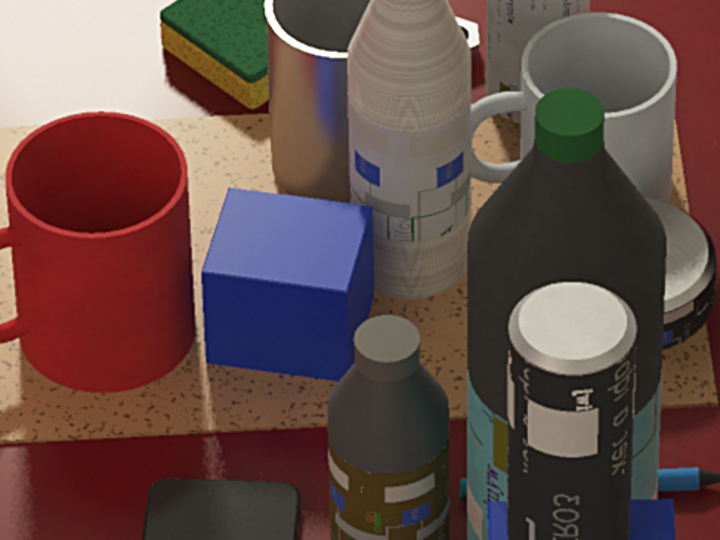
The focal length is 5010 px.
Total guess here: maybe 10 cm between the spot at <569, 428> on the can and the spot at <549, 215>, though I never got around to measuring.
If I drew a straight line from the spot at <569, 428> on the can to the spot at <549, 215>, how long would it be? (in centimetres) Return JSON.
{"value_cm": 12}
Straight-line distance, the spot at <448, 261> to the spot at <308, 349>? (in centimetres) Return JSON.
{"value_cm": 9}
